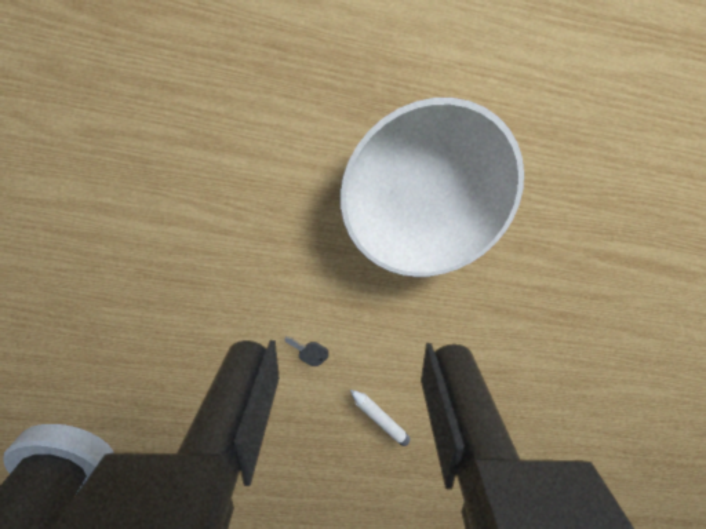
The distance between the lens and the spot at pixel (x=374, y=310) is 268 millimetres.
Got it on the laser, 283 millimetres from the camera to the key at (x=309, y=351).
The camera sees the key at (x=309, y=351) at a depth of 283 millimetres.
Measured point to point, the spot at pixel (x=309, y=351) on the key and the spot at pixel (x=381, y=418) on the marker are 102 millimetres apart.
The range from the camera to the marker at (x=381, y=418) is 317 millimetres.
